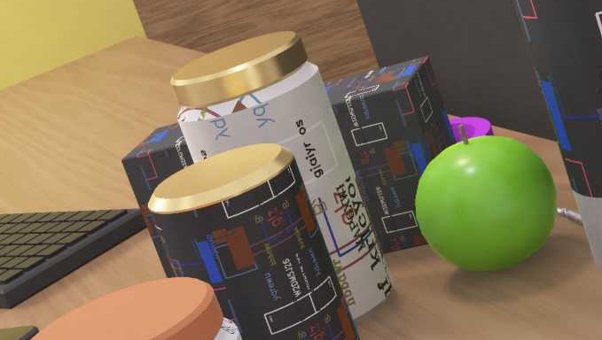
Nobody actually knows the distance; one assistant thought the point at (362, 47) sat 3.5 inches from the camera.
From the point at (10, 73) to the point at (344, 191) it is 50 inches.
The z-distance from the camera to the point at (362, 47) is 154.5 inches.
